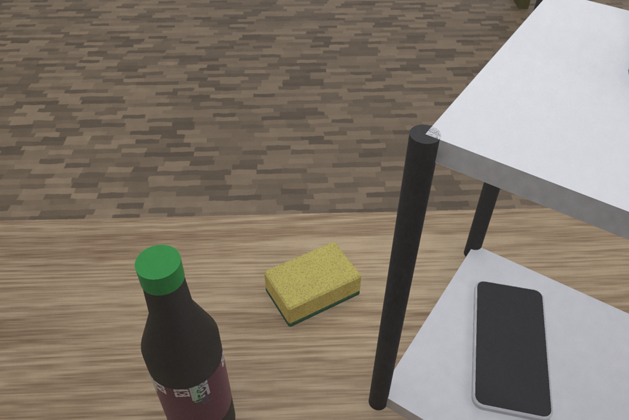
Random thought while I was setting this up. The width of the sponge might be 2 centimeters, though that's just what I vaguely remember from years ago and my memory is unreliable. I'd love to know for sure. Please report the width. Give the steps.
Distance: about 62.9 cm
Opposite edges: (300, 255), (326, 309)
Size in pixels = sqrt((326 - 300)^2 + (309 - 255)^2) = 60 px
Focal length: about 570 px
True size = distance * size in pixels / focal length = 62.9 * 60 / 570 = 6.6 cm
